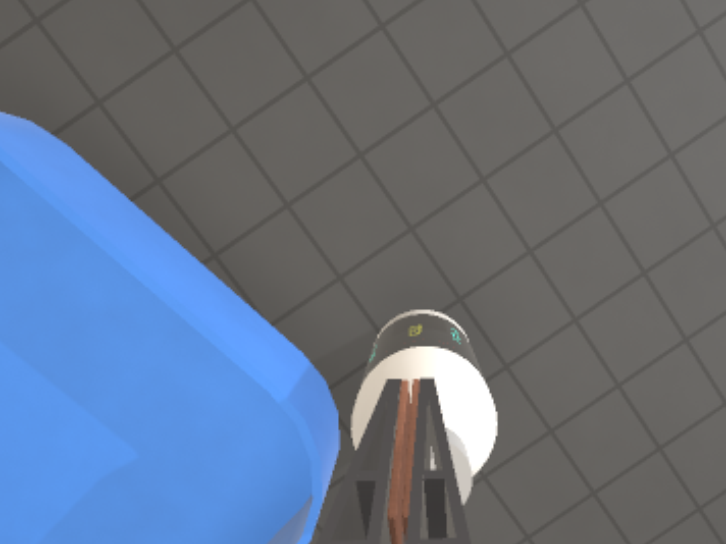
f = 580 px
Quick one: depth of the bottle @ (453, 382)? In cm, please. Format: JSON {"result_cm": 22.3}
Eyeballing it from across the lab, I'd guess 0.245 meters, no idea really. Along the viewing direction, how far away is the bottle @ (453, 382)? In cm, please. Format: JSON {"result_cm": 22.3}
